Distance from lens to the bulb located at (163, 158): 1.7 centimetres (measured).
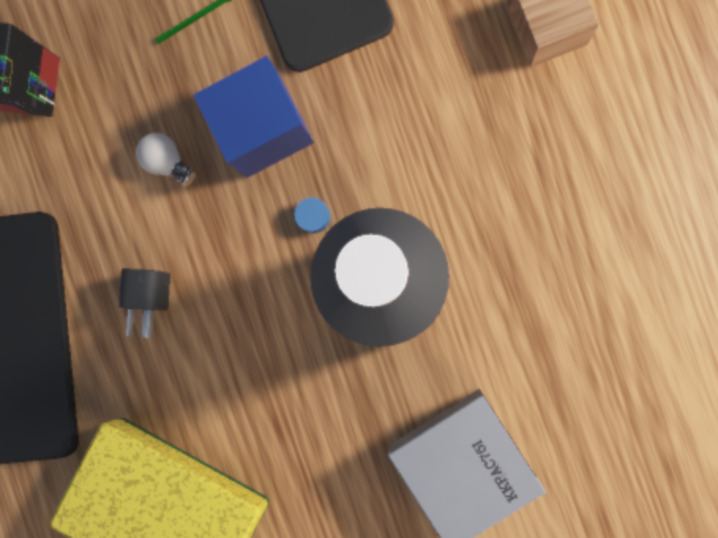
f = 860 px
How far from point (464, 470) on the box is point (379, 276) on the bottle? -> Approximately 17 centimetres.
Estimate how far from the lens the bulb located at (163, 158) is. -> I think there's been a mix-up: it looks like 53.1 centimetres, not 1.7 centimetres.
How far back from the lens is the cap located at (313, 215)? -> Roughly 52.9 centimetres from the viewpoint.
